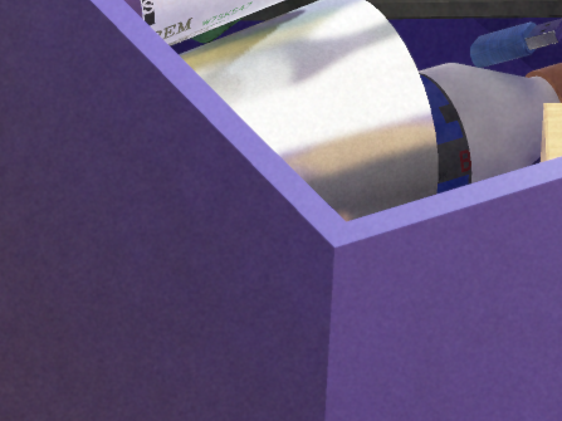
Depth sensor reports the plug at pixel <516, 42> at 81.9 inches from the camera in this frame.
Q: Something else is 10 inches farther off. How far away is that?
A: That comes to 91.9 inches.
